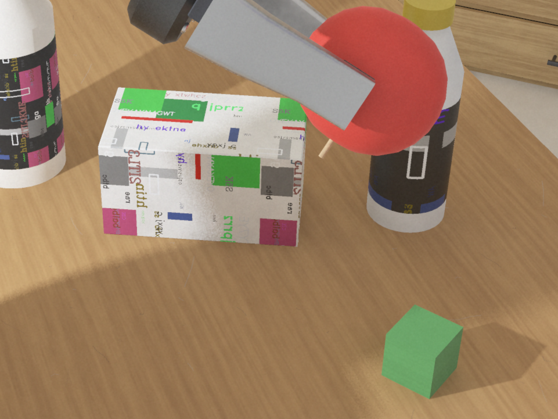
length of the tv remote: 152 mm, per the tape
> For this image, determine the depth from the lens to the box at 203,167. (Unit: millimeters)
I'd say 733 mm.
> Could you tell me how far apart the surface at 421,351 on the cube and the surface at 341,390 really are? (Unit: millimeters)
The distance is about 51 mm.
